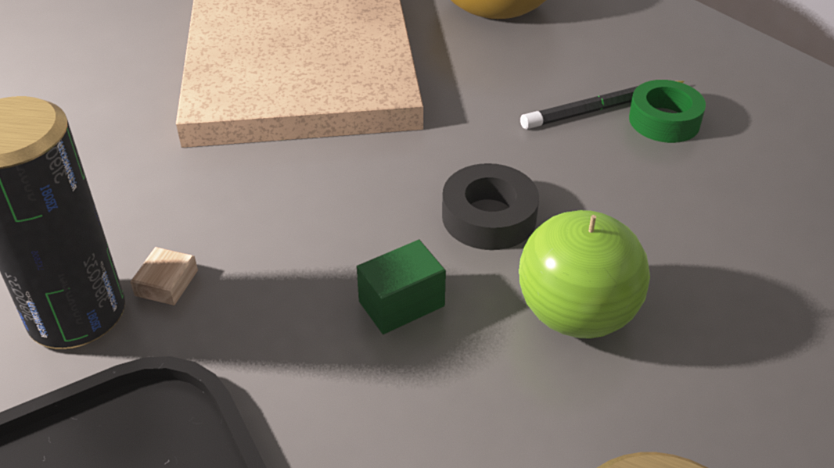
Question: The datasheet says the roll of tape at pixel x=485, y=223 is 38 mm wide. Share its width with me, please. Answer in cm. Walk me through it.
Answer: True span = 3.8 cm (your figure)
So the width is 3.8 cm.
